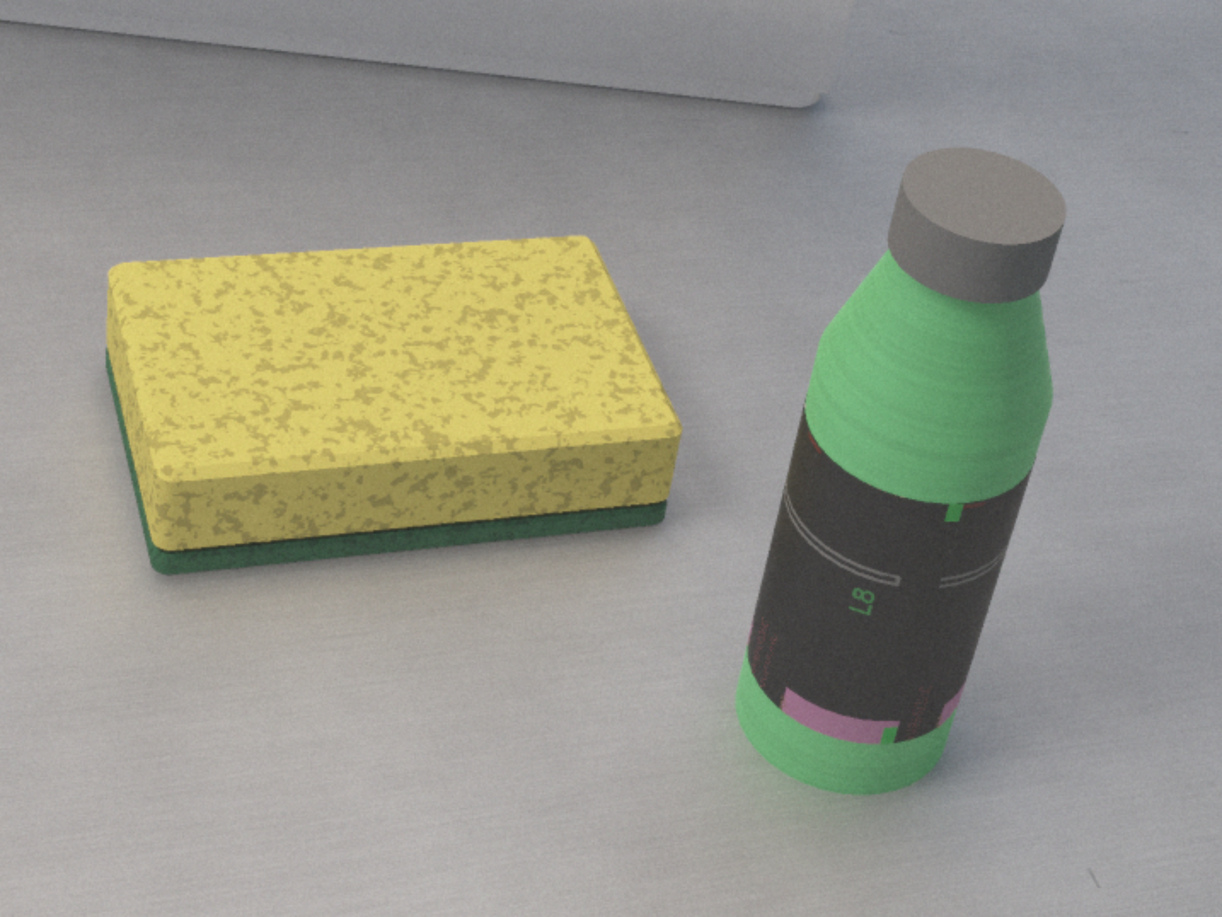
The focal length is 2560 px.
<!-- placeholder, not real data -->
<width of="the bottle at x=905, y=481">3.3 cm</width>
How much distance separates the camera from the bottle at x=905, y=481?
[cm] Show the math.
Real span ≈ 4.4 cm
Edge pixels: (794, 442), (1021, 499)
Span in the image = √((1021 - 794)² + (499 - 442)²) = 234 px
Depth = focal length · real span / span in the image = 2560 · 4.4 / 234 = 48.1 cm
